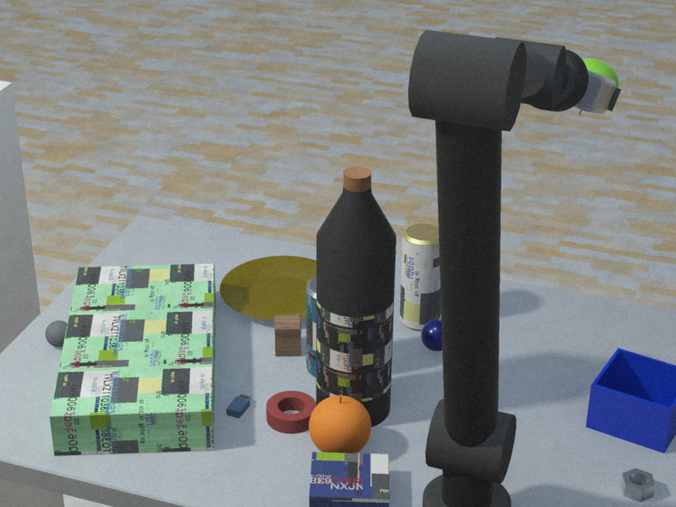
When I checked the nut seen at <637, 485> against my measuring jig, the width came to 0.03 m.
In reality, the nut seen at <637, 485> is 0.03 m wide.
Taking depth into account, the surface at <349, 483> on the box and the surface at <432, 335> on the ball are 0.25 m apart.
